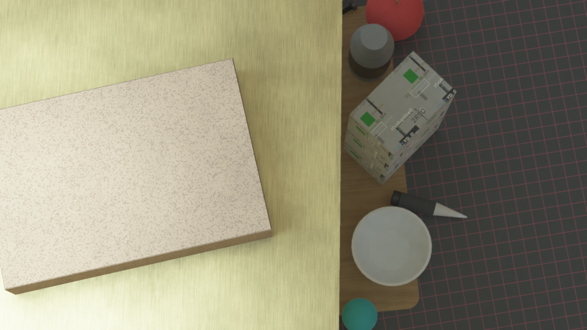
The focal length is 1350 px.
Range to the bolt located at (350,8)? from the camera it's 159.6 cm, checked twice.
159.6 cm
